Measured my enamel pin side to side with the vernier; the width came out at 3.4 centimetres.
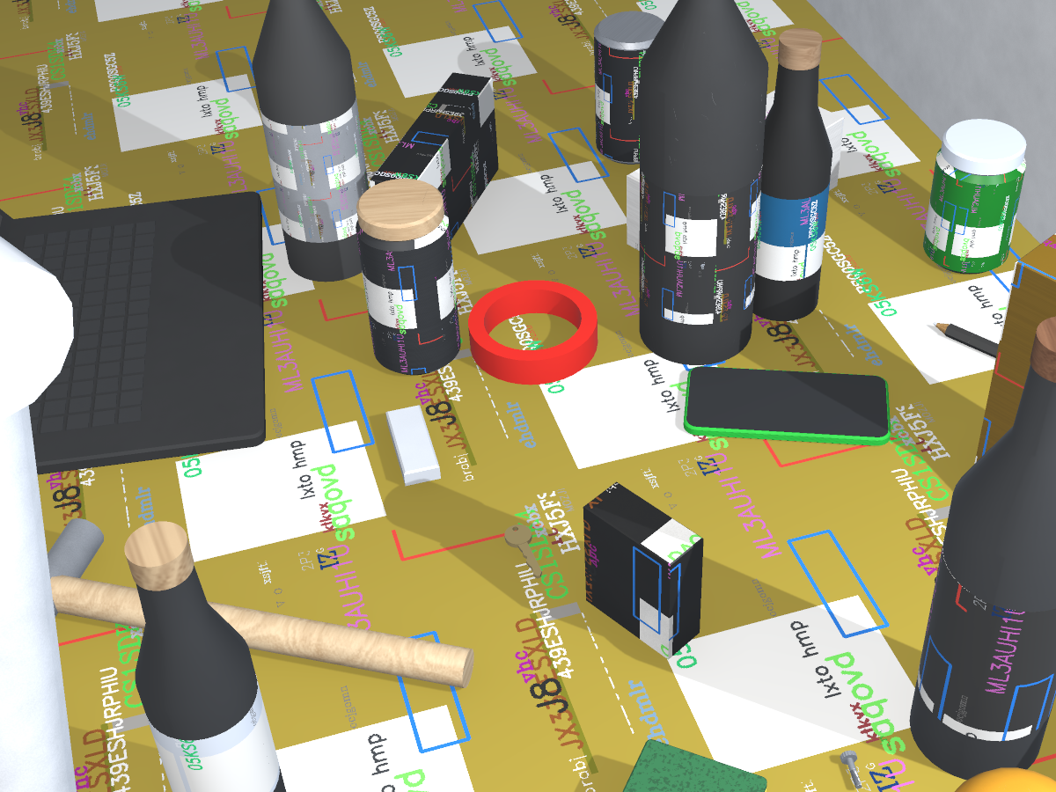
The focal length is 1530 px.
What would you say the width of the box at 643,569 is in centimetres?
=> 8.9 centimetres
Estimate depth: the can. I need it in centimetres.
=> 132.6 centimetres
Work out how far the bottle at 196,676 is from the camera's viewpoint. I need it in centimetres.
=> 76.6 centimetres
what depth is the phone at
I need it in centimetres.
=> 111.8 centimetres
